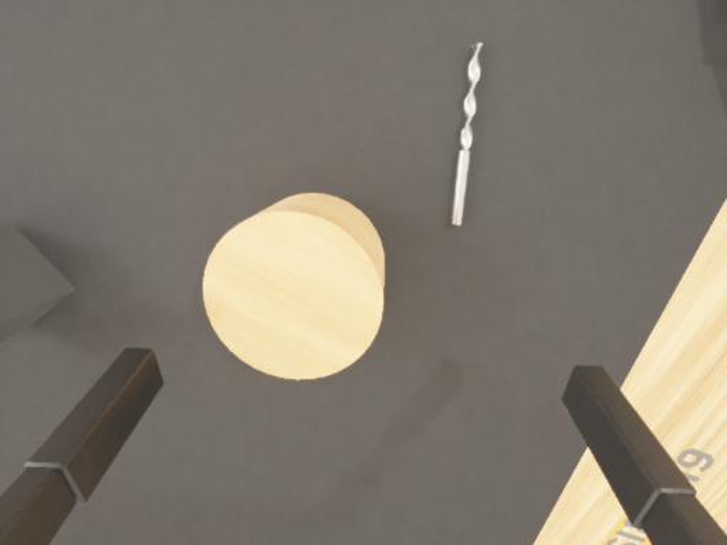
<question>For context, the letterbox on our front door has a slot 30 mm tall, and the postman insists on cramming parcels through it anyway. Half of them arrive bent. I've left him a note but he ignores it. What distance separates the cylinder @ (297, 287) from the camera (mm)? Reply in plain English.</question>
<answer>Along the camera's viewing axis, the cylinder @ (297, 287) is 102 mm out.</answer>
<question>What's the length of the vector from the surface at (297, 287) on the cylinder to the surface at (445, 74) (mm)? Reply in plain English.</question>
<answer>Going straight from the surface at (297, 287) on the cylinder to the surface at (445, 74) covers 78 mm.</answer>
